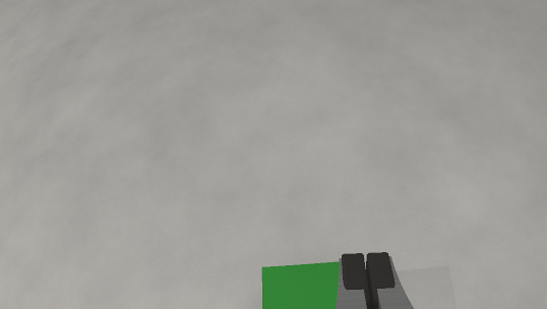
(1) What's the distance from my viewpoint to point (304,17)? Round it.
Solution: 31cm
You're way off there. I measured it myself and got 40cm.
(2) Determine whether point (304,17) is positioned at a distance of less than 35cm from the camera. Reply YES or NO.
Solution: NO
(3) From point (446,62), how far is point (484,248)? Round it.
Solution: 18cm
